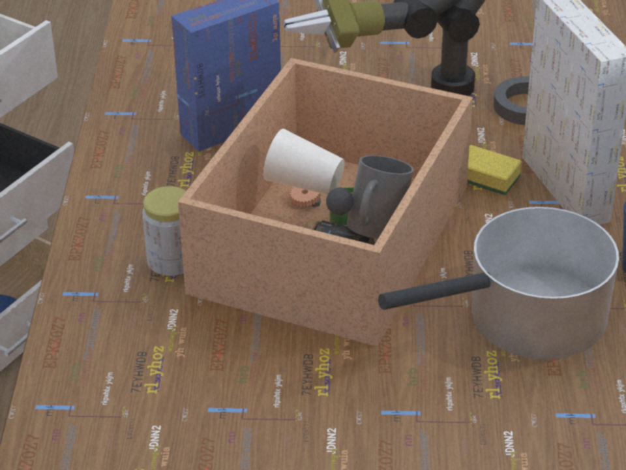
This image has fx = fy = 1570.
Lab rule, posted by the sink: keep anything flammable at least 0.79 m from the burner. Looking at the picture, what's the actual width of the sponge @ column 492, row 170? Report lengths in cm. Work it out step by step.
Distance ≈ 248.3 cm
Edge pixels: (468, 163), (517, 179)
Size in the image = sqrt((517 - 468)^2 + (179 - 163)^2) = 52 px
Physical size = distance * size in the image / focal length = 248.3 * 52 / 1570 = 8.2 cm
